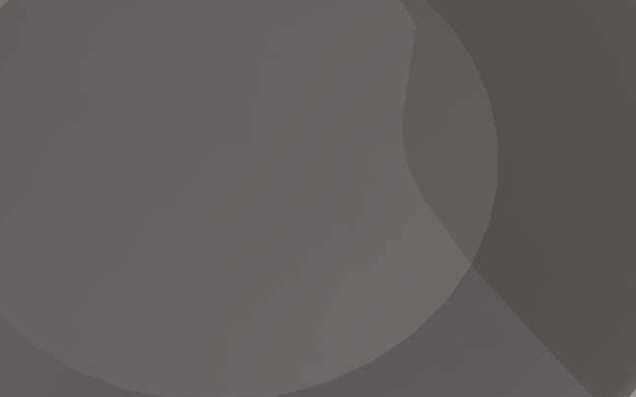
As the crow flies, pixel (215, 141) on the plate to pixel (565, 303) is 9.9 centimeters.
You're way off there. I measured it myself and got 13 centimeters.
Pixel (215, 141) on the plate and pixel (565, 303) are 13 centimeters apart.
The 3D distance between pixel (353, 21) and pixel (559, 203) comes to 10 centimeters.
